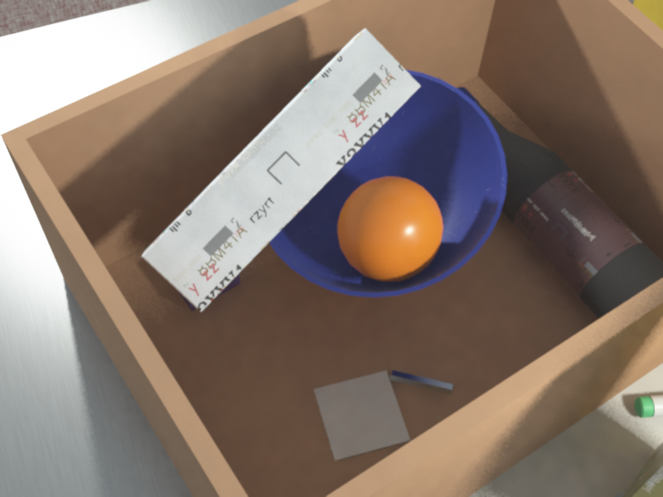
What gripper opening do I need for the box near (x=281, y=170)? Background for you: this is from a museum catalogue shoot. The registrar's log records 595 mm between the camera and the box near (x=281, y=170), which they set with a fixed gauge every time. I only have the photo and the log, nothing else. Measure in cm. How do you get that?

Distance = 59.5 cm, as given
Endpoints: (252, 141), (311, 198)
Apparent span = sqrt((311 - 252)^2 + (198 - 141)^2) = 82 px
Focal length ≈ 930 px
True span = distance * apparent span / focal length = 59.5 * 82 / 930 = 5.2 cm
